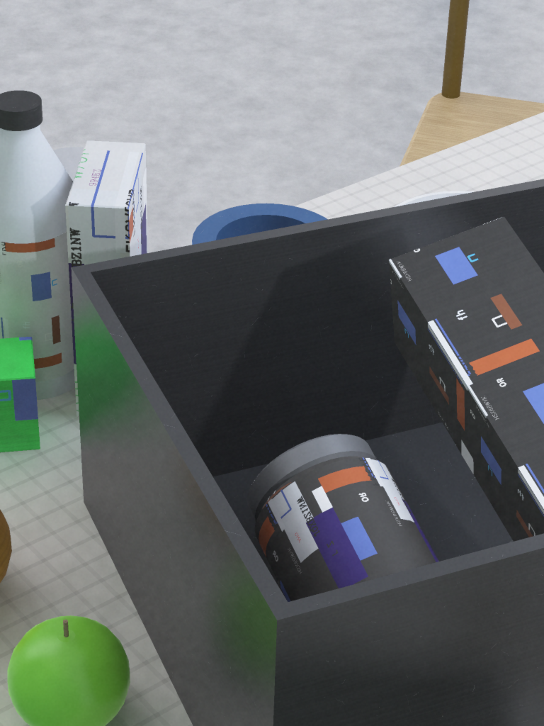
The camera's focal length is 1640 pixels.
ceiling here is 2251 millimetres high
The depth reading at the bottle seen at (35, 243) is 1028 millimetres.
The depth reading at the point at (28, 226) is 1021 millimetres.
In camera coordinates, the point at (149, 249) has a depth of 2965 millimetres.
